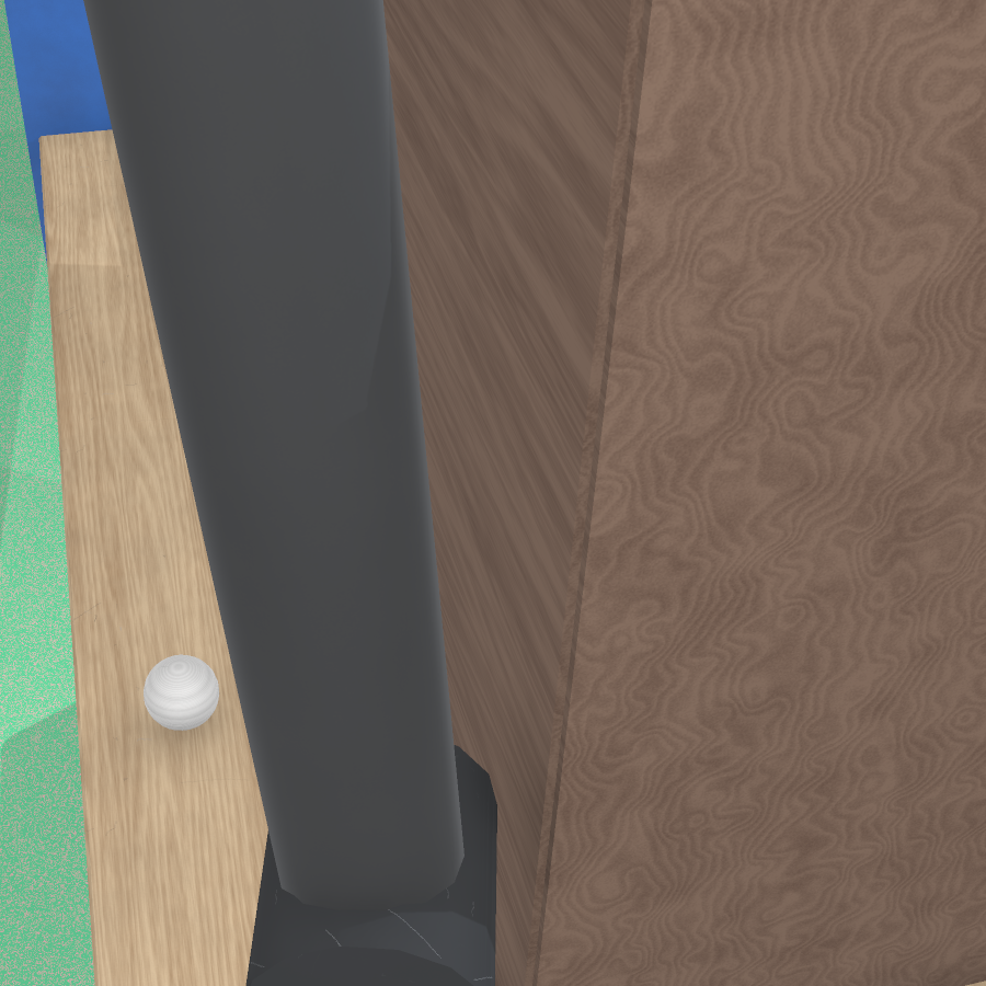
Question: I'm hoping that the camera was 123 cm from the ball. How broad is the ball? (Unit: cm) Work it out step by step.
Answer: Depth ≈ 84.0 cm
Edge pixels: (144, 692), (218, 692)
Size in the image = 218 − 144 = 74 px
Focal length ≈ 1610 px
Real size = depth × size in the image / focal length = 84.0 × 74 / 1610 = 3.9 cm
